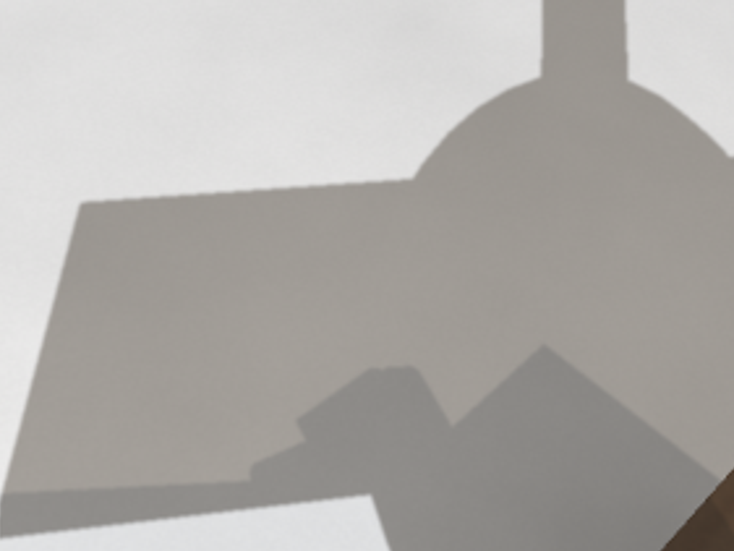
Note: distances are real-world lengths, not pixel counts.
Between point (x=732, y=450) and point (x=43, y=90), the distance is 12.4 cm.
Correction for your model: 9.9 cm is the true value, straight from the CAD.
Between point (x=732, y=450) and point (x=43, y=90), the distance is 9.9 cm.
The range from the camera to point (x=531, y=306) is 14.8 cm.
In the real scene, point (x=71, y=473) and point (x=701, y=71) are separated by 10.4 cm, point to point.
